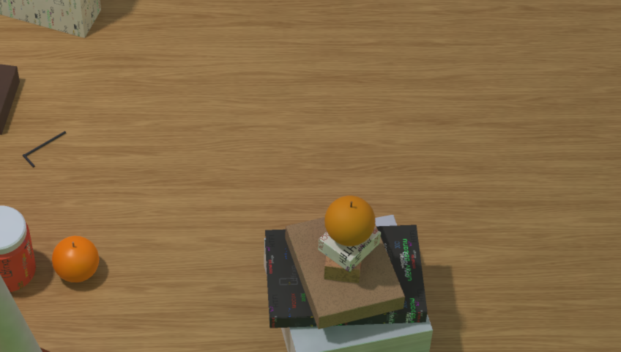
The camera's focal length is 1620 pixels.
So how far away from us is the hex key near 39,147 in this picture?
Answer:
2.34 m.
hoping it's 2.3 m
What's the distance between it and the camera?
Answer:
2.34 m.
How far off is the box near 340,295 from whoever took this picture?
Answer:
2.06 m.
